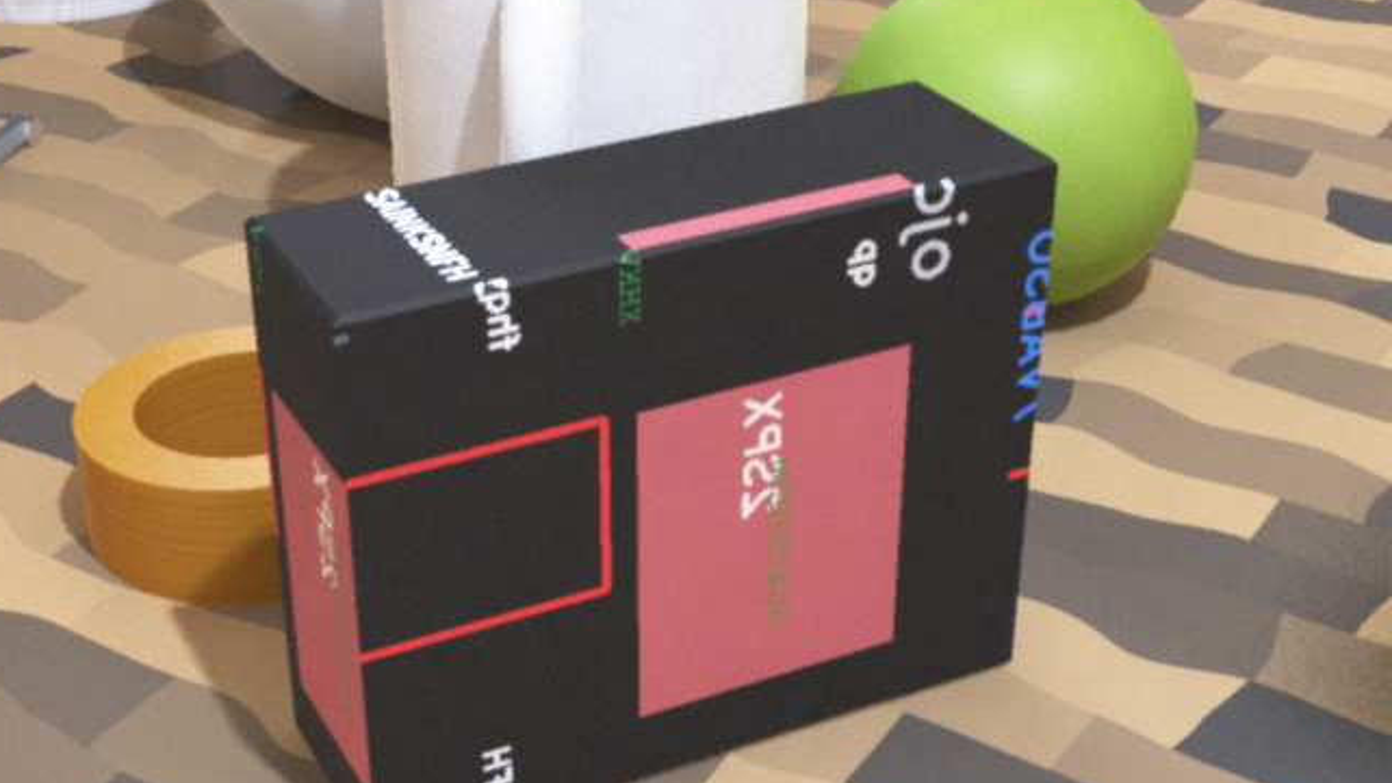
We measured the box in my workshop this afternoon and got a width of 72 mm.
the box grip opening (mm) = 72
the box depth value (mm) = 192
